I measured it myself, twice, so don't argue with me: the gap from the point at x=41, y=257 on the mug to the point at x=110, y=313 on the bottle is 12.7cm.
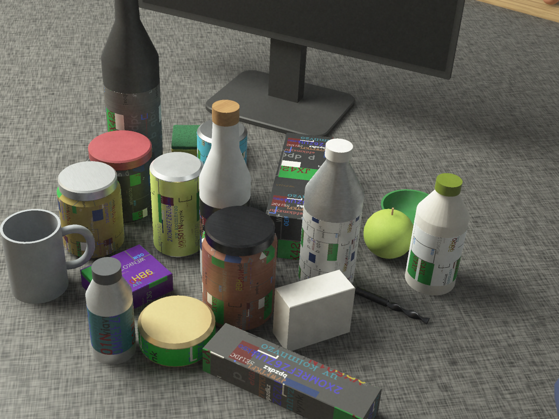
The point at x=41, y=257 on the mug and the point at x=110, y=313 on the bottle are 12.7cm apart.
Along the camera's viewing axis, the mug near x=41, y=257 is 86.2cm out.
